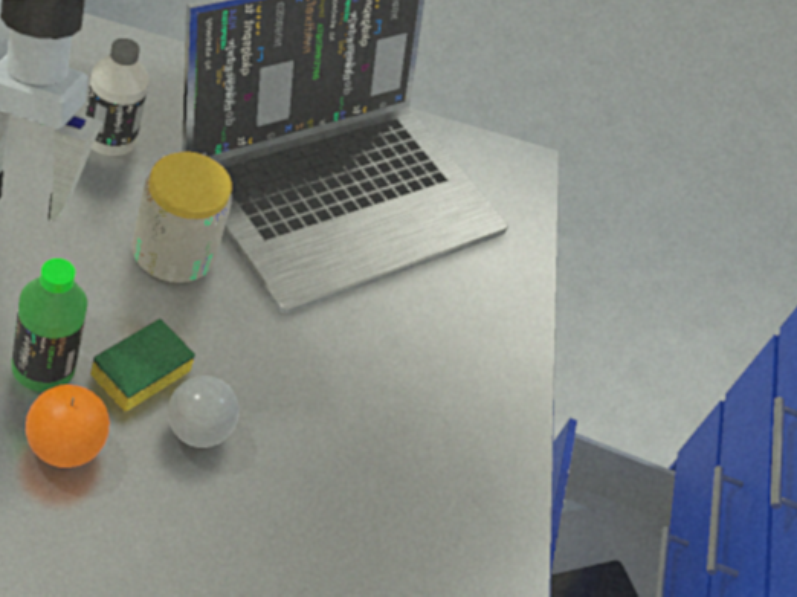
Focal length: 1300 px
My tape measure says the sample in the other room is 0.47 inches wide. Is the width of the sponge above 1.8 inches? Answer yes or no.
yes

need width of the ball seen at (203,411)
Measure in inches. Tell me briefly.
The width of the ball seen at (203,411) is 2.5 inches.

